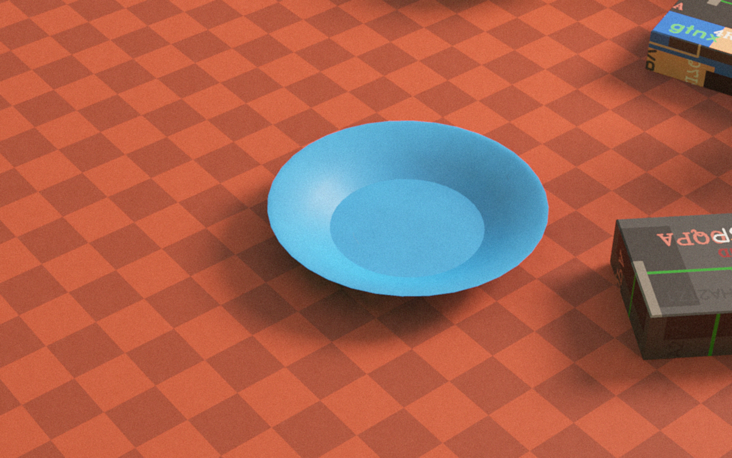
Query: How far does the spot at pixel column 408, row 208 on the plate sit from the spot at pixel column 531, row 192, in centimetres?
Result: 6.7 centimetres
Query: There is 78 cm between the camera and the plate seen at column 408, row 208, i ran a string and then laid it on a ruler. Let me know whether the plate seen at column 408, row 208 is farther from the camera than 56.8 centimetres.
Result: yes
